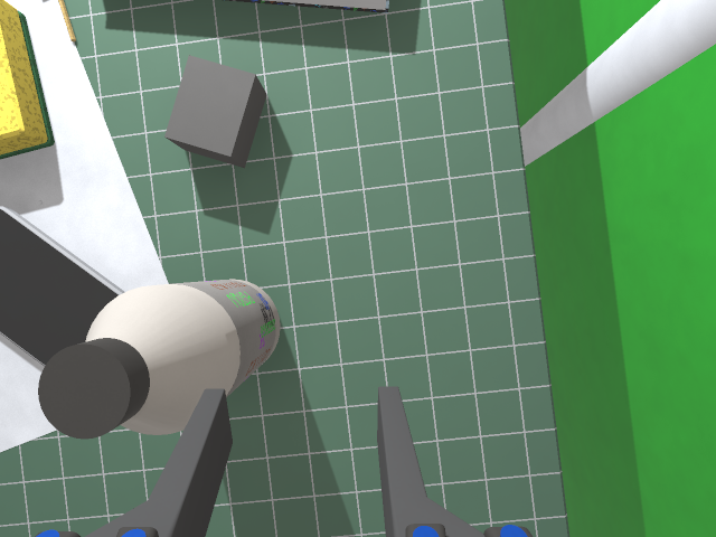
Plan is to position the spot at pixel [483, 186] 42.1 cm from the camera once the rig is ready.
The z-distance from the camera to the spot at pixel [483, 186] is 30.1 cm.
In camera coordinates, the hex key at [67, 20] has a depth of 30.2 cm.
